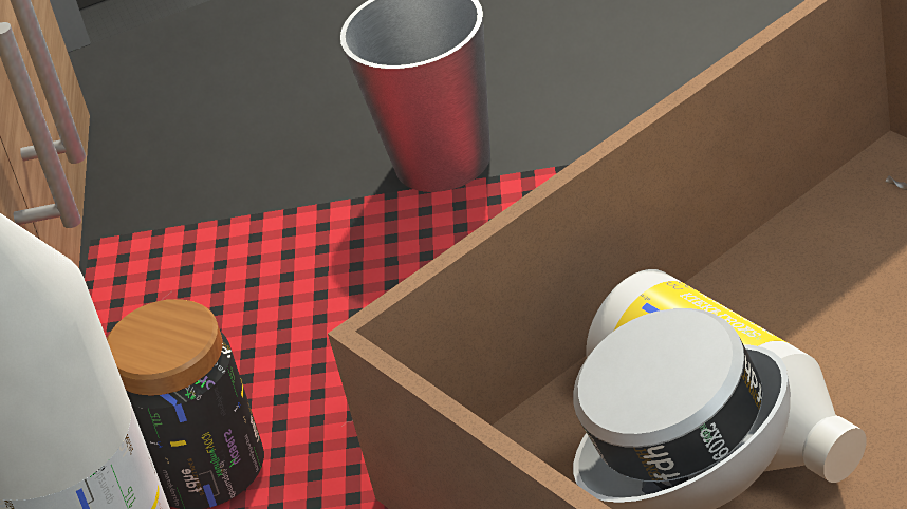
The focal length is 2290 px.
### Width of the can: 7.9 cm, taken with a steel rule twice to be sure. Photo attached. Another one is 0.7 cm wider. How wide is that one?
8.6 cm

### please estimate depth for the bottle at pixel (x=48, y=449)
about 97.6 cm

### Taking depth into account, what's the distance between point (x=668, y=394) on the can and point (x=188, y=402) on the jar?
about 24.3 cm

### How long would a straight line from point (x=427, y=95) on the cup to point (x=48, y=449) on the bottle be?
about 38.8 cm

